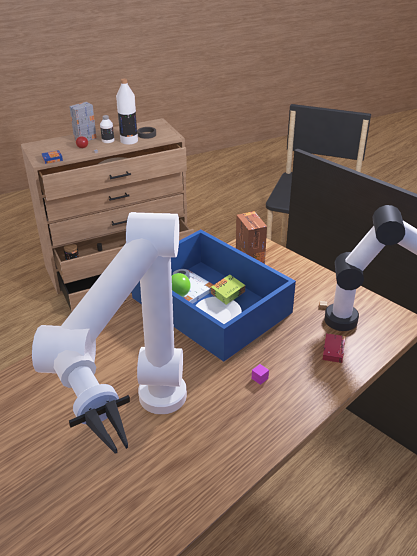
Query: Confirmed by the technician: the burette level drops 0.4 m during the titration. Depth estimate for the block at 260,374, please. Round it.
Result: I'd estimate 1.6 m.
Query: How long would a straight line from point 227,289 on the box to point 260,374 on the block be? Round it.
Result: About 0.3 m, straight-line.
